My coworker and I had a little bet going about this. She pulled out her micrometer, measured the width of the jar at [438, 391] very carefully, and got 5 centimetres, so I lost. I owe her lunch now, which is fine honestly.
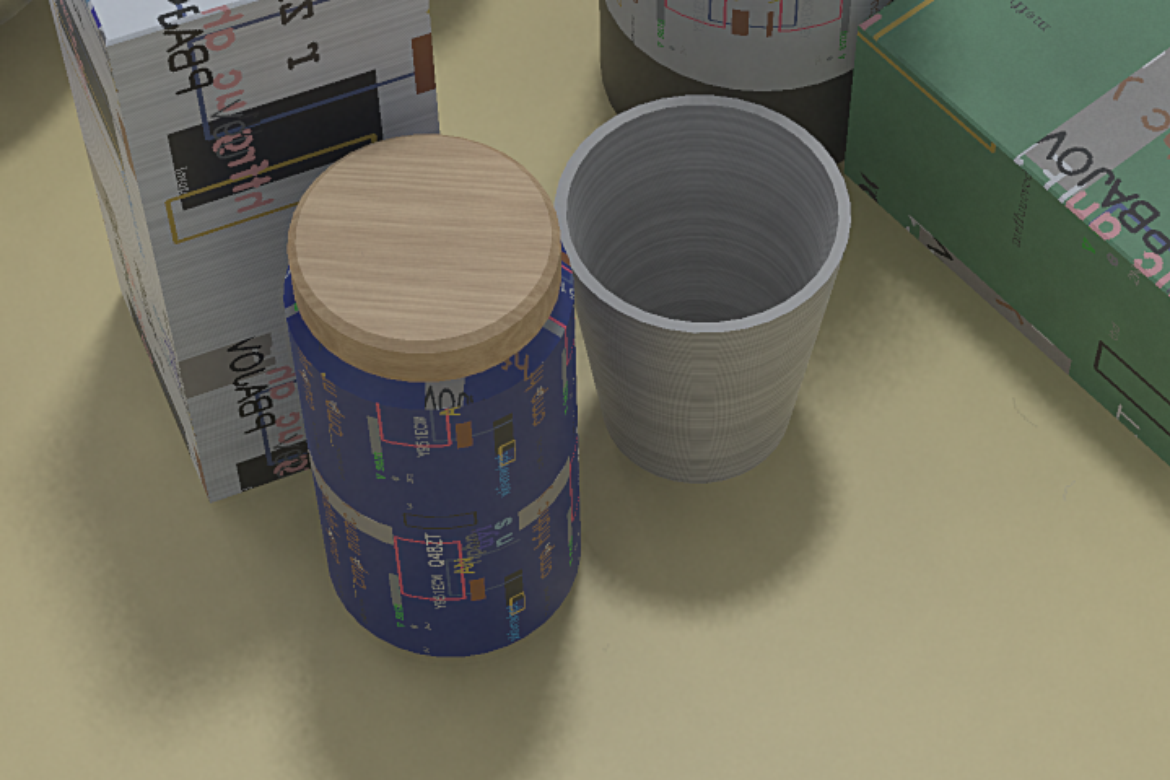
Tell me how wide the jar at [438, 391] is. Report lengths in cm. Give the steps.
Real span = 5.0 cm (as stated)
There's nothing to calculate: the width is 5.0 cm.
